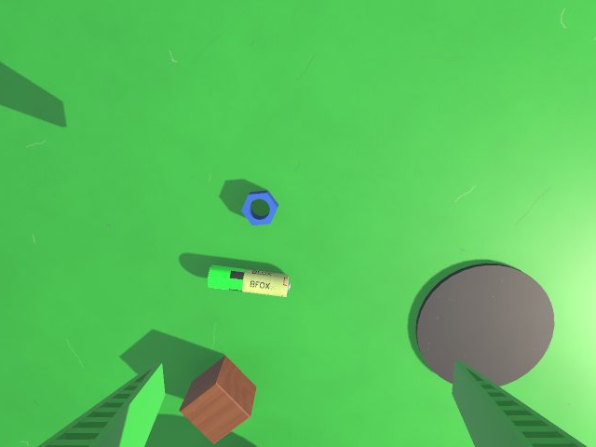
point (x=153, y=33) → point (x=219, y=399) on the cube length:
22.1 centimeters
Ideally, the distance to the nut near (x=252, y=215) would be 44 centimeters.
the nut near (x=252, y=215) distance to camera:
25.8 centimeters
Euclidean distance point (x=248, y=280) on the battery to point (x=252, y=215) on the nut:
4.1 centimeters
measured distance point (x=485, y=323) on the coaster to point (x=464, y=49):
17.1 centimeters
